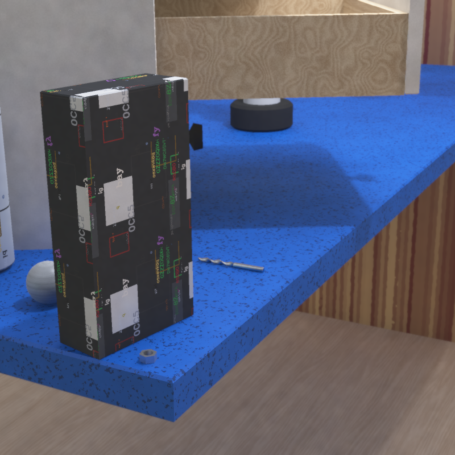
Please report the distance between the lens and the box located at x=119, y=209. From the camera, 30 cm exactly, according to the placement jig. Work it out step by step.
Distance ~ 30.0 cm (given)
No estimate is needed, so the answer is 30.0 cm.
